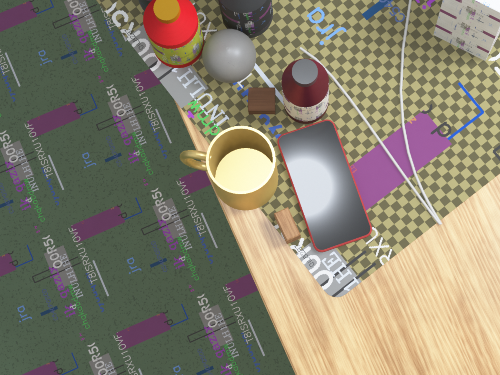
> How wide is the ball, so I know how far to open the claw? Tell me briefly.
I'd estimate 0.07 meters.
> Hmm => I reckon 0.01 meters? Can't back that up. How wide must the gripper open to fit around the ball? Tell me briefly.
Something like 0.07 meters.
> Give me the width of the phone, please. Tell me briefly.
About 0.07 meters across.
